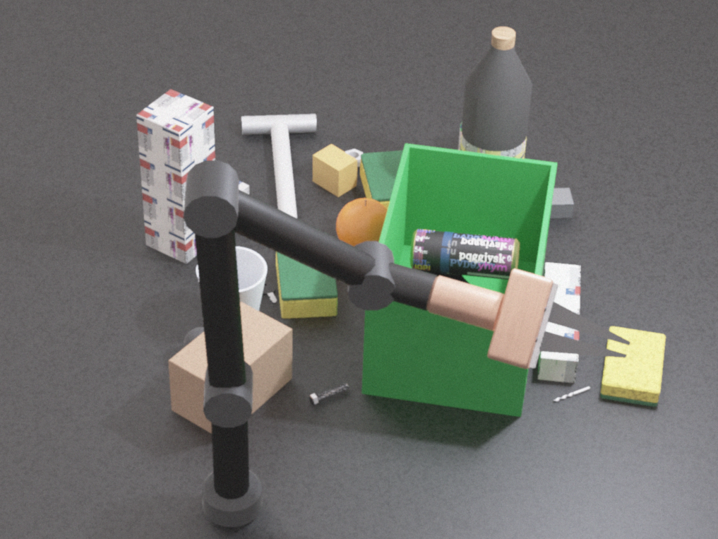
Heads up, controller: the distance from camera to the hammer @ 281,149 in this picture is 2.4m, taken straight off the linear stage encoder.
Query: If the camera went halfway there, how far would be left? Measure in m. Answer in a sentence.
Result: That comes to 1.2m.
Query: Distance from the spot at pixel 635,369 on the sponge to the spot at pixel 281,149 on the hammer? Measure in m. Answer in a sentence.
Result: I get 0.64m.
